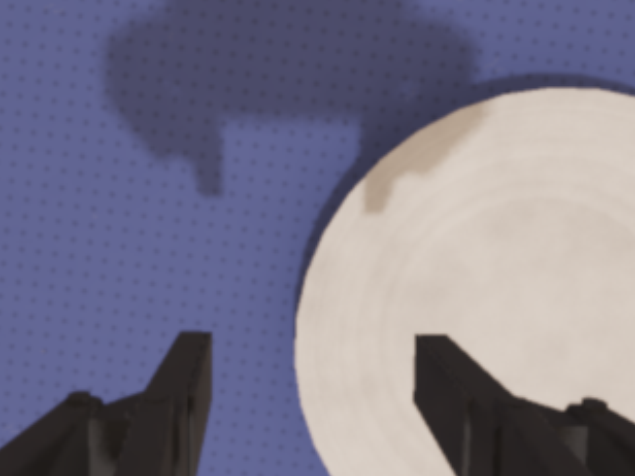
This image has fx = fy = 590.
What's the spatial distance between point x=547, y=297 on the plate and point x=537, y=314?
10 mm.
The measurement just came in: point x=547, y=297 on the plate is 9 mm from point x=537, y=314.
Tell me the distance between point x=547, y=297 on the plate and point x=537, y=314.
9 mm.
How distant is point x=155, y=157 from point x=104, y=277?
62 mm.
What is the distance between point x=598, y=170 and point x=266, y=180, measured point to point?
148 mm.
